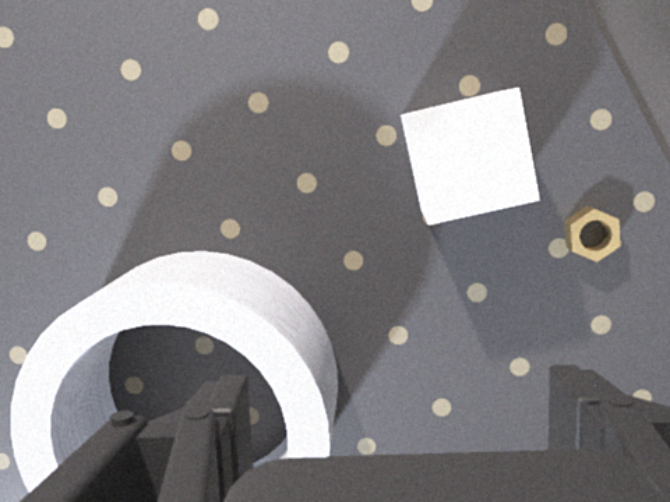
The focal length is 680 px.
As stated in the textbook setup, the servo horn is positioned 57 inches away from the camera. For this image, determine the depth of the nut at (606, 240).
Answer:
9.3 inches
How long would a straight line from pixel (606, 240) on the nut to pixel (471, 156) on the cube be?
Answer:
2.6 inches
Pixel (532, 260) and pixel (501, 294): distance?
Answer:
0.7 inches
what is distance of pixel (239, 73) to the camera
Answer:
9.3 inches
